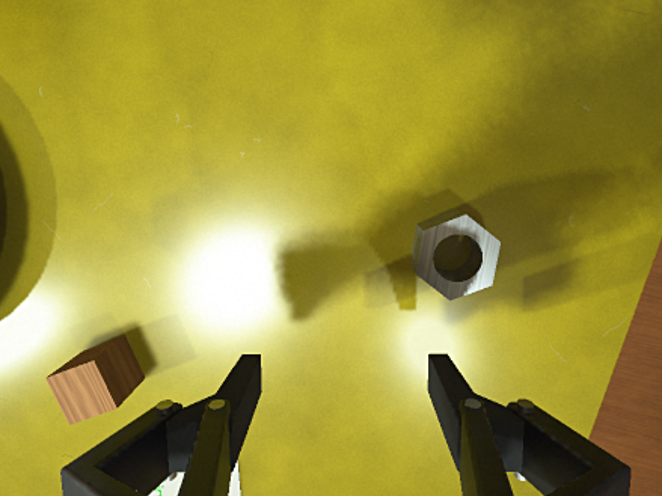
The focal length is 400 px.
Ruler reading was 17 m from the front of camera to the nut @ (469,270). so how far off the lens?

It looks closer to 17.2 centimeters, so I'd double-check that 17 m.

